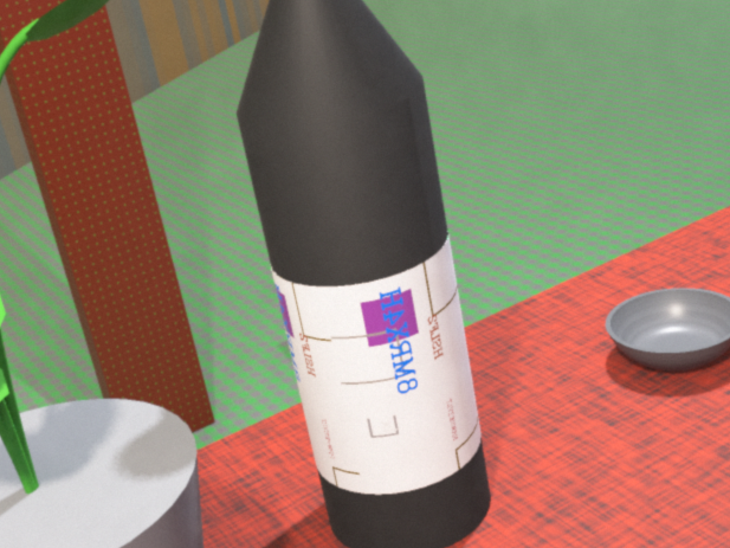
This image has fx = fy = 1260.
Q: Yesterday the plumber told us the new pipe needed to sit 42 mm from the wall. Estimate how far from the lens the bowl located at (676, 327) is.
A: 789 mm.
